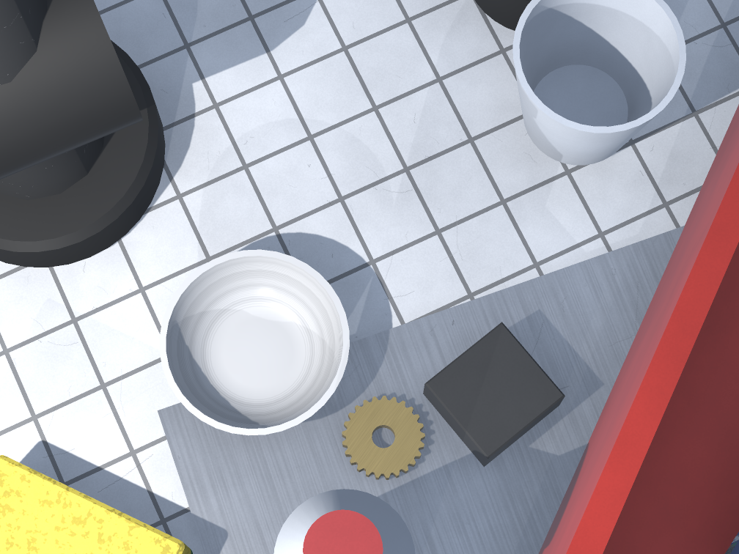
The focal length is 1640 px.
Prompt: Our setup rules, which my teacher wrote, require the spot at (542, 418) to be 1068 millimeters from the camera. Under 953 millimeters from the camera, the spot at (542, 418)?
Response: Yes

